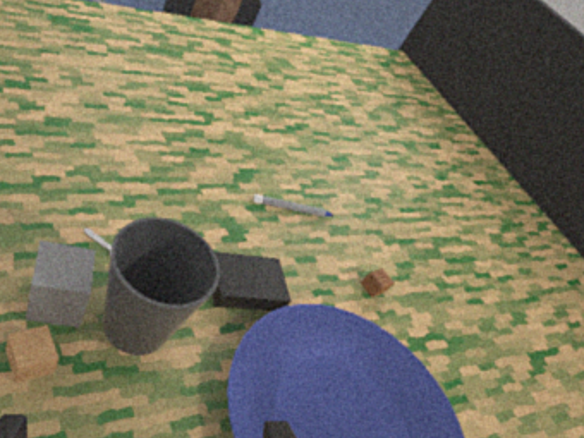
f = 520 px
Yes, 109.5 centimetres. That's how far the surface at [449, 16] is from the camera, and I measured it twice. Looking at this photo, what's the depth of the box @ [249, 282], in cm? 52.1 centimetres
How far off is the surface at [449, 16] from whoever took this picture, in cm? 109.5 centimetres
